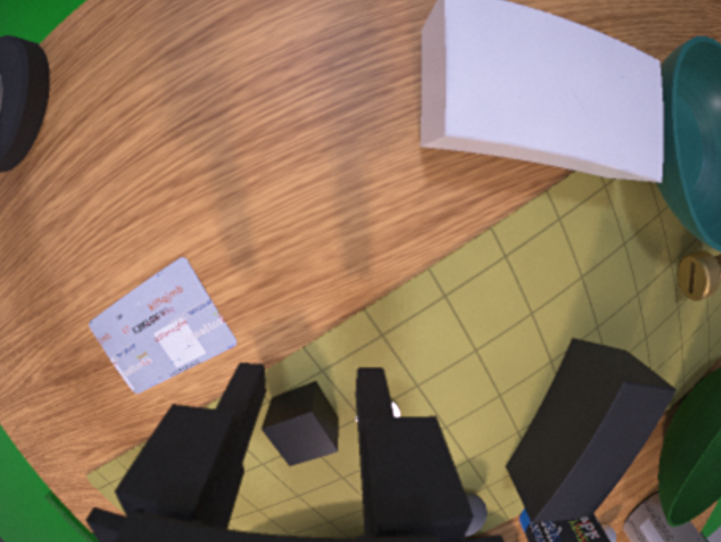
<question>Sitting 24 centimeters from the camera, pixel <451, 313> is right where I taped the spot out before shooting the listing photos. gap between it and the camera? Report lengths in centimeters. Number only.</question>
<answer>24</answer>
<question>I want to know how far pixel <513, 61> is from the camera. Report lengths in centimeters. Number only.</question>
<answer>15</answer>
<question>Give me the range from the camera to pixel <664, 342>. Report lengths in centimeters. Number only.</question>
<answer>26</answer>
